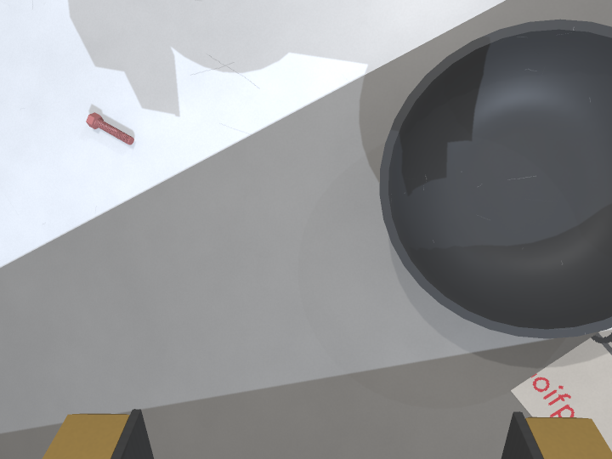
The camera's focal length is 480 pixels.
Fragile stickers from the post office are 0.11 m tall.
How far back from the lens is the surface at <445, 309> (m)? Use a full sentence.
The camera sees the surface at <445, 309> at a depth of 0.19 m.
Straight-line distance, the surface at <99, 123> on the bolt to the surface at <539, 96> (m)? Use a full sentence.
The Euclidean distance from the surface at <99, 123> on the bolt to the surface at <539, 96> measures 0.19 m.
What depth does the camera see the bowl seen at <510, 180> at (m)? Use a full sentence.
The z-distance from the camera to the bowl seen at <510, 180> is 0.17 m.
